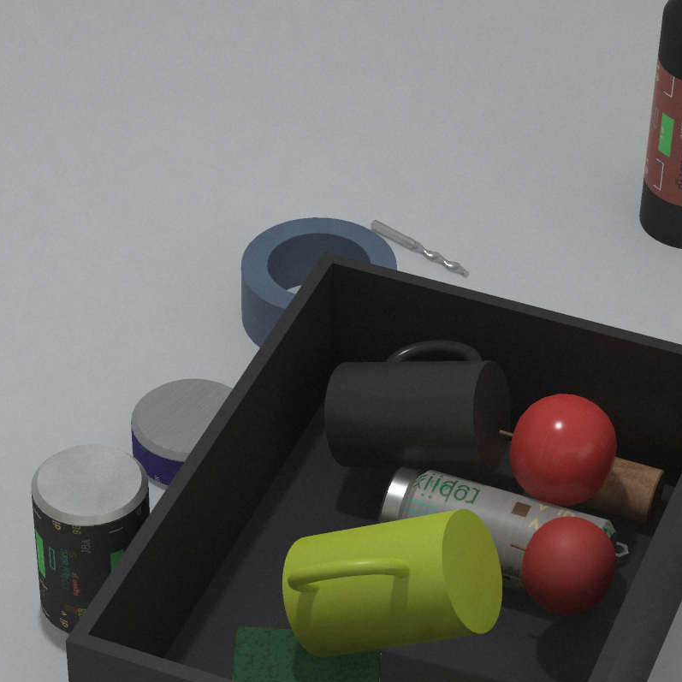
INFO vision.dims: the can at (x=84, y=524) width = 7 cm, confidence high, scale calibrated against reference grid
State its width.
7 cm

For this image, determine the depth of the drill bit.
209 cm

